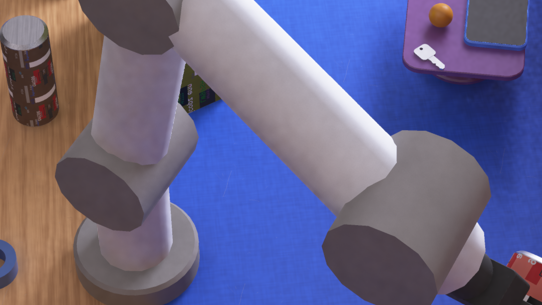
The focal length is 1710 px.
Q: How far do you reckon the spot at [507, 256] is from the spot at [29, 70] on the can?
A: Roughly 0.55 meters.
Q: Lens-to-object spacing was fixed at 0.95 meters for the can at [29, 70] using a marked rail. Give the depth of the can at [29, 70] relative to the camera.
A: Using the given value, 0.95 meters.
